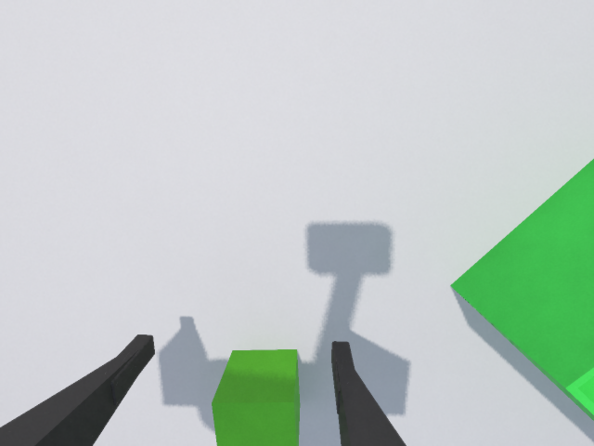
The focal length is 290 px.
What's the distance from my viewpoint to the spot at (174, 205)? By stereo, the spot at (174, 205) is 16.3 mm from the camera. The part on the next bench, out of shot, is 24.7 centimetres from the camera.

About 16.3 centimetres, going by the photo. Is 16.3 mm a typo?

